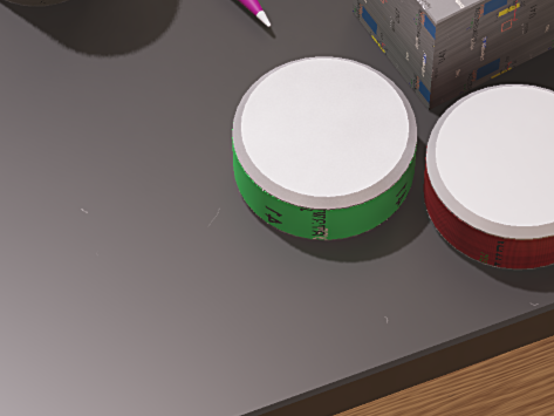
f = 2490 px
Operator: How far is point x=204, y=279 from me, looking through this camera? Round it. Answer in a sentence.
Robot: The camera is 114 cm from point x=204, y=279.
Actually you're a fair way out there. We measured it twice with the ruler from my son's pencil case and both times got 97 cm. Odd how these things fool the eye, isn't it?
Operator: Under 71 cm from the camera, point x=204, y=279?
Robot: no
